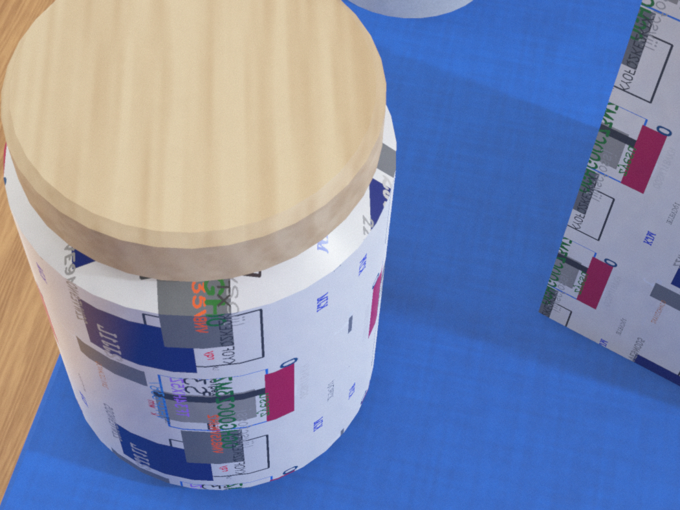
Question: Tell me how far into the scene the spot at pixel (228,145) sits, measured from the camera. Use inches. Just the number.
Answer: 8.7

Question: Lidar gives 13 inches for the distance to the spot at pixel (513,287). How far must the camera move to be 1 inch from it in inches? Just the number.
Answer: 12

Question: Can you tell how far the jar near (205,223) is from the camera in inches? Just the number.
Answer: 8.2

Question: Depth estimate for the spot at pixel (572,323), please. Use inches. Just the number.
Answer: 12.6

